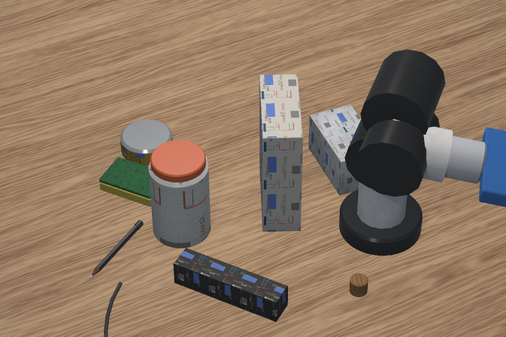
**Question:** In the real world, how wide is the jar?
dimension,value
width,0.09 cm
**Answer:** 0.09 cm can't be right. It looks like about 0.09 metres.

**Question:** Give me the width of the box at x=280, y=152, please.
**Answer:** 0.06 metres.

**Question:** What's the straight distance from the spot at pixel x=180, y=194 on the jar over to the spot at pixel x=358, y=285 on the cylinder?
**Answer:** 0.29 metres.

